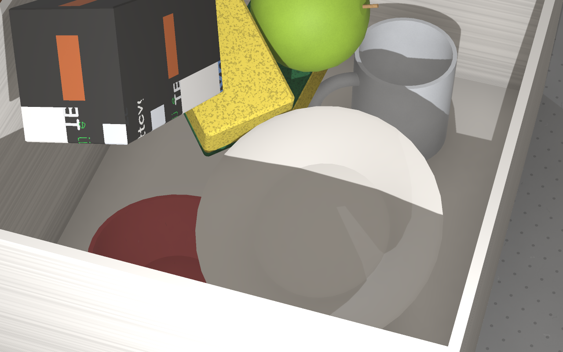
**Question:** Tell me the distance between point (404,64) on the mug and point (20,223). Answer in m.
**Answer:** 0.312 meters

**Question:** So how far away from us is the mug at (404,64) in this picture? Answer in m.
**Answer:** 0.965 meters

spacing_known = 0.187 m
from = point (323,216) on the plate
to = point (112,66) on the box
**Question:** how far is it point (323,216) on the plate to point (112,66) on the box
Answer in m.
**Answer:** 0.187 meters

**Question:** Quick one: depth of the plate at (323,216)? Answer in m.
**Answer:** 0.803 meters

